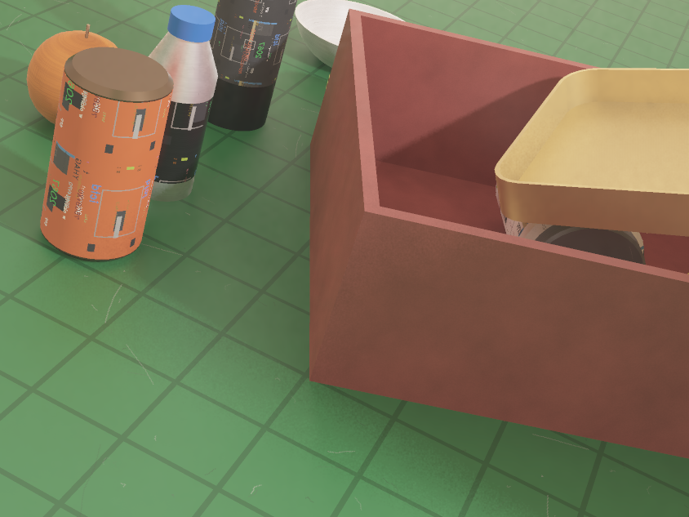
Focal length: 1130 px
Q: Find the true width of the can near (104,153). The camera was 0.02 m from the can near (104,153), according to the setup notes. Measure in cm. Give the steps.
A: 0.02 m can't be right, so I'll go by the picture.
Distance ≈ 69.1 cm
Edge pixels: (52, 144), (156, 165)
Span in the image = √((156 - 52)² + (165 - 144)²) = 106 px
Physical span = distance · span in the image / focal length = 69.1 · 106 / 1130 = 6.5 cm
